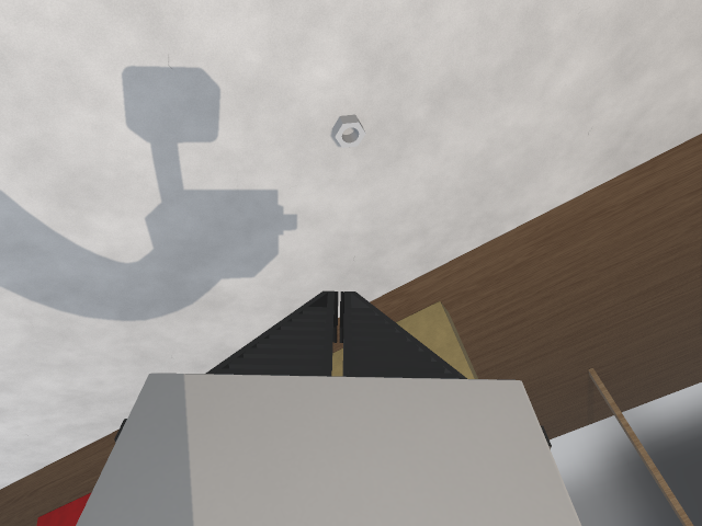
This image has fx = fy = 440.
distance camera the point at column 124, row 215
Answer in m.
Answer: Approx. 0.328 metres
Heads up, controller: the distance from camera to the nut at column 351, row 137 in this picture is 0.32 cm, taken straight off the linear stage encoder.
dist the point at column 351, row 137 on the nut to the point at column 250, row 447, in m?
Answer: Approx. 0.276 metres
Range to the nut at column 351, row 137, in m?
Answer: About 0.317 metres, going by the photo. Is 0.32 cm a typo?
